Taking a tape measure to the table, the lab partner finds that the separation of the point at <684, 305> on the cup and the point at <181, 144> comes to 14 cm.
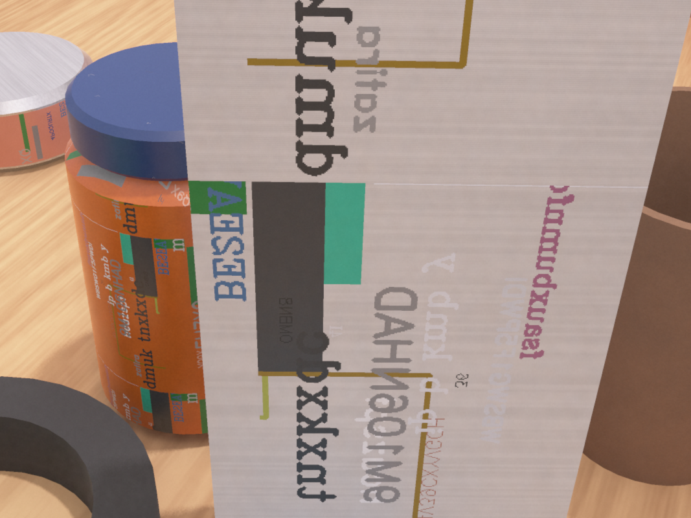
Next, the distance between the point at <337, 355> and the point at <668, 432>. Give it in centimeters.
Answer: About 16 centimeters.
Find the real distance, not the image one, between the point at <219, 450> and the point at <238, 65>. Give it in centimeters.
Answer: About 8 centimeters.
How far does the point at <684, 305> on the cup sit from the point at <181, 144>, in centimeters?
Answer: 14 centimeters.
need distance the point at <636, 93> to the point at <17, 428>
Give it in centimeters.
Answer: About 22.3 centimeters.
